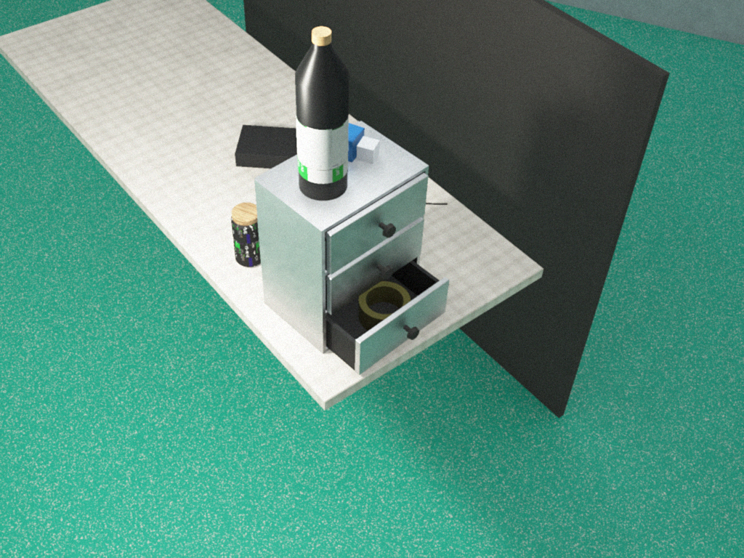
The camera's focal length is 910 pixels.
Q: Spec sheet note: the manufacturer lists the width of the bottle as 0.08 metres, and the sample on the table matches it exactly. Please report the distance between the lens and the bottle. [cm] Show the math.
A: True size = 8.0 cm (your figure)
Edge pixels: (296, 114), (348, 114)
Apparent size = 348 - 296 = 52 px
Depth = focal length × true size / apparent size = 910 × 8.0 / 52 = 140.0 cm
